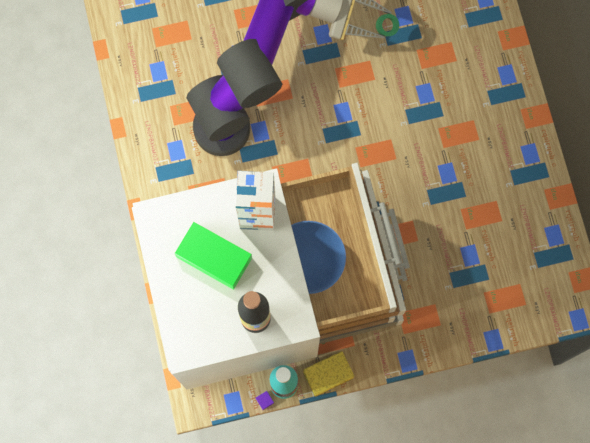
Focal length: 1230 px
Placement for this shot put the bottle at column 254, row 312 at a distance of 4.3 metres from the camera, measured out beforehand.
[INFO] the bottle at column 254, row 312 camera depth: 4.3 metres
